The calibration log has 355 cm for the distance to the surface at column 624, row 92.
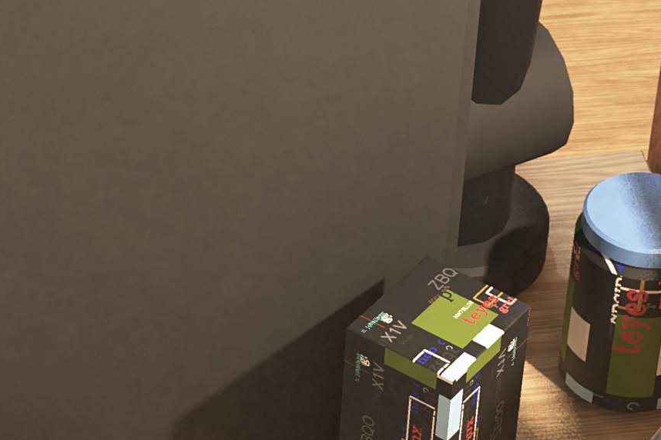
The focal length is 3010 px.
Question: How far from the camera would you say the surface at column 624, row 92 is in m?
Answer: 3.55 m

